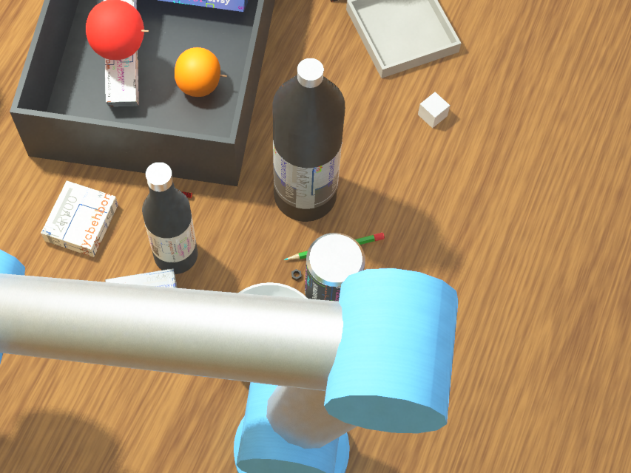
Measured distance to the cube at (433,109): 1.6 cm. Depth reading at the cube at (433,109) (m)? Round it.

About 1.58 m, going by the photo. Is 1.6 cm a typo?

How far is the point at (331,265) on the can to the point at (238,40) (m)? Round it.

0.44 m

